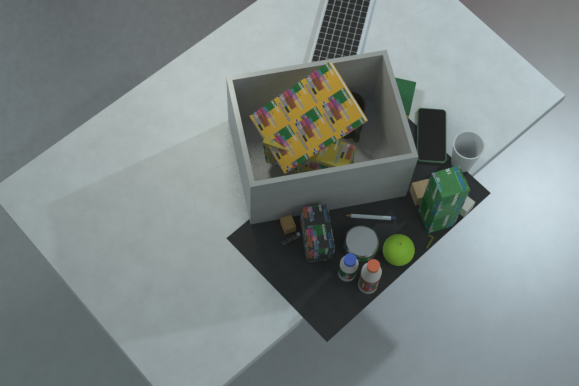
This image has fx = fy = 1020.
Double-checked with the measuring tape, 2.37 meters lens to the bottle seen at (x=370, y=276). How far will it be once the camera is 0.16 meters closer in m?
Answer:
That comes to 2.21 meters.
